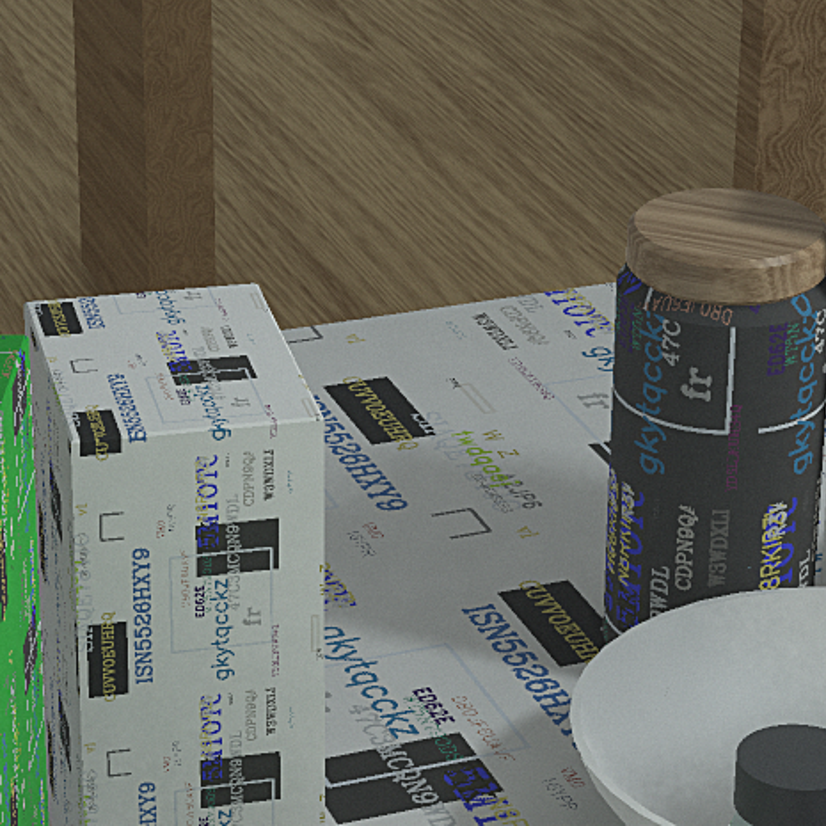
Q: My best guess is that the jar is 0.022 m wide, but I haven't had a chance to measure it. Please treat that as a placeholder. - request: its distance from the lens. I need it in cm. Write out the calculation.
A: Actual size ≈ 6.6 cm
Opposite edges: (611, 414), (824, 422)
Size in pixels = √((824 − 611)² + (422 − 414)²) = 213 px
Focal length ≈ 3410 px
Distance from the camera = focal length × actual size ÷ size in pixels = 3410 × 6.6 ÷ 213 = 105.7 cm
